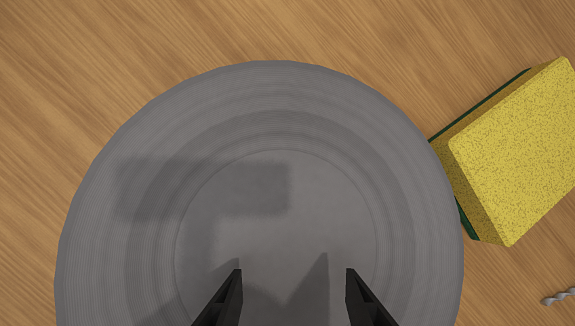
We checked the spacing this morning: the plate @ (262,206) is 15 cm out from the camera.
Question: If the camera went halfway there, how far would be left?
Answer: 7.5 cm

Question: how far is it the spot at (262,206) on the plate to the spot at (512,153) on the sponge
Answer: About 14.1 cm

